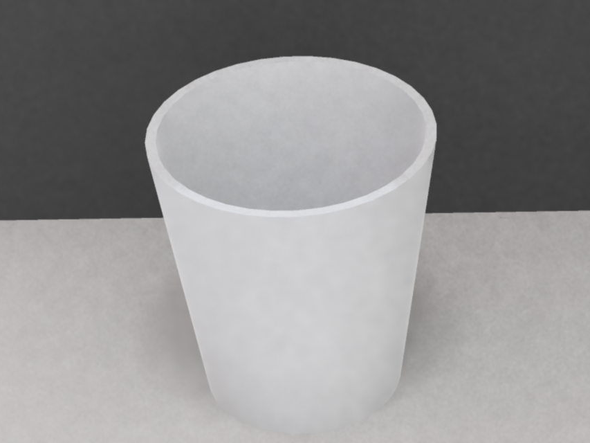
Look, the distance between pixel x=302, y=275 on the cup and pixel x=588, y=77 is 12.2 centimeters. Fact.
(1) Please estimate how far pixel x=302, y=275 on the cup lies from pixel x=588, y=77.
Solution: 12.2 centimeters
